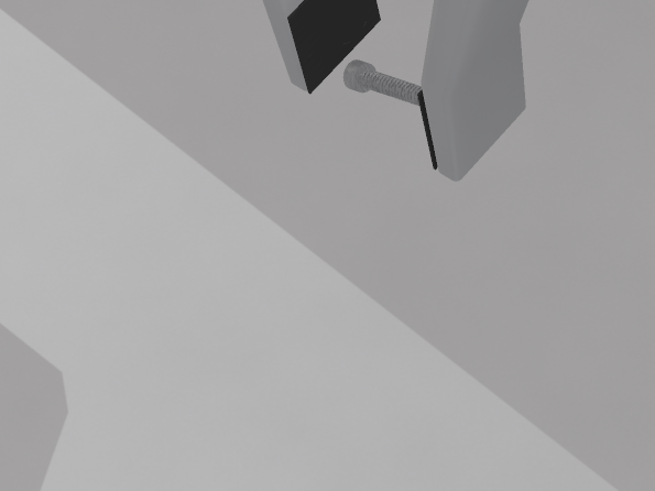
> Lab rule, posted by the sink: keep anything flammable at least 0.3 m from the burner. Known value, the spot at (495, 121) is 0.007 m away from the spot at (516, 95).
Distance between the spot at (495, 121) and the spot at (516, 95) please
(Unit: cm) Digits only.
0.7
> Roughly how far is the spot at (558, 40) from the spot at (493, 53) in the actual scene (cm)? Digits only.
16.7
